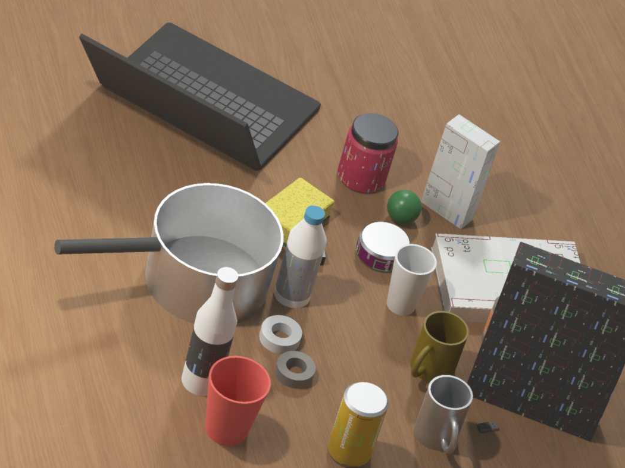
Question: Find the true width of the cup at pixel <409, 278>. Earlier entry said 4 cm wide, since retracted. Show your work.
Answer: Distance from the camera ~ 348.4 cm
Opposite edges: (391, 276), (427, 283)
Apparent size = sqrt((427 - 391)**2 + (283 - 276)**2) = 37 px
Focal length ~ 2250 px
Actual size = distance from the camera * apparent size / focal length = 348.4 * 37 / 2250 = 5.7 cm
